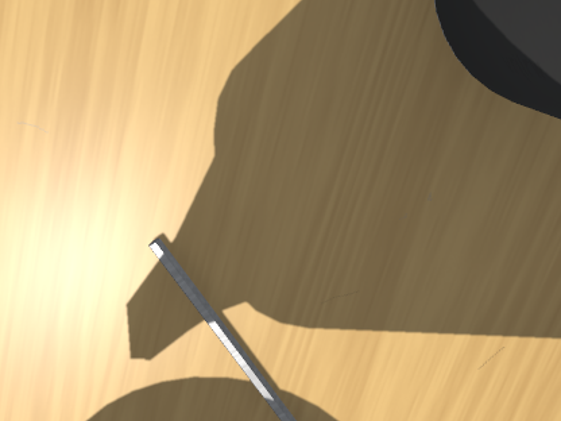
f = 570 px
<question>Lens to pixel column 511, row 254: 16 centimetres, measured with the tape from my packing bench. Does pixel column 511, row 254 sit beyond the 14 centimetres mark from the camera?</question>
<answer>Yes.</answer>
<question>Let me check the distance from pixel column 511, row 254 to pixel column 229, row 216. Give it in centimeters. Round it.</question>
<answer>8 centimetres.</answer>
